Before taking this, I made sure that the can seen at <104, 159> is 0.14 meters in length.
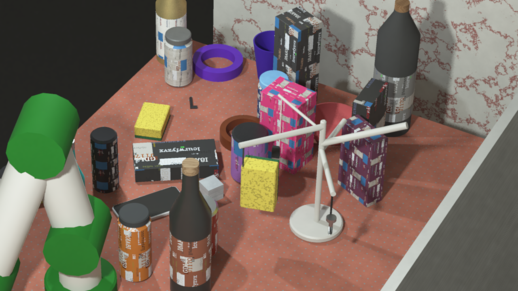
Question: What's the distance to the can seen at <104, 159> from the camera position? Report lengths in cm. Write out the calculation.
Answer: Physical size ≈ 14.0 cm (as stated)
Opposite edges: (103, 126), (106, 193)
Size in pixels = sqrt((106 - 103)^2 + (193 - 126)^2) = 67 px
Focal length ≈ 1500 px
Depth = focal length * physical size / size in pixels = 1500 * 14.0 / 67 = 313.4 cm
